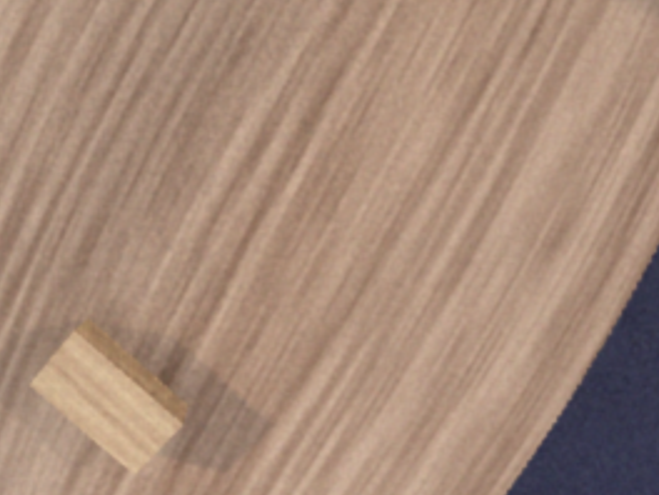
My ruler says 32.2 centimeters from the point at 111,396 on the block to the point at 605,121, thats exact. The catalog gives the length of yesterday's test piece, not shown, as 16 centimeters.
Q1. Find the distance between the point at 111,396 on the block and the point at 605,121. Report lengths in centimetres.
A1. 32.2 centimeters

